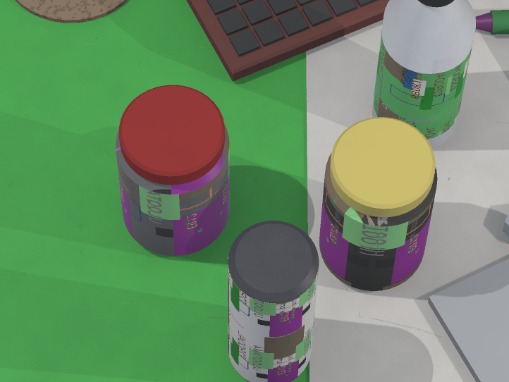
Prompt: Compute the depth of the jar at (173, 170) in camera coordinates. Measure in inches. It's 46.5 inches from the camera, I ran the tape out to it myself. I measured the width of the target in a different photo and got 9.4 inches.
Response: 46.5

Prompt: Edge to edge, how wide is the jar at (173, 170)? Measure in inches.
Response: 2.7

